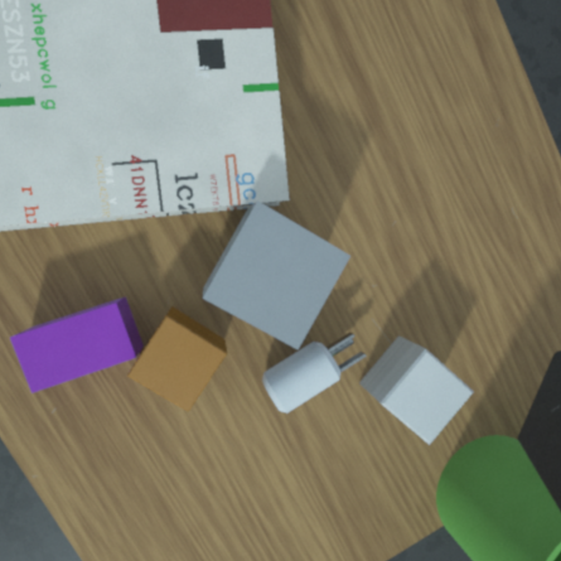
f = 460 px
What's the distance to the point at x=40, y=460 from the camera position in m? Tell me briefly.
About 0.249m from the camera.
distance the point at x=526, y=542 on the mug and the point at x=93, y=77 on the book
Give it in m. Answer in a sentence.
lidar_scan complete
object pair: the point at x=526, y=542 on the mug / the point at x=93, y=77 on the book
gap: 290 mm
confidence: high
It's 0.29m, as stated.
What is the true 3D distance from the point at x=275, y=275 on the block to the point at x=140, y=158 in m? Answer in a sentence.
It comes to 0.083m.
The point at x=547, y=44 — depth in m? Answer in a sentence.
The depth is 0.277m.
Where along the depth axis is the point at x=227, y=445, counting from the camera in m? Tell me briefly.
Depth: 0.266m.
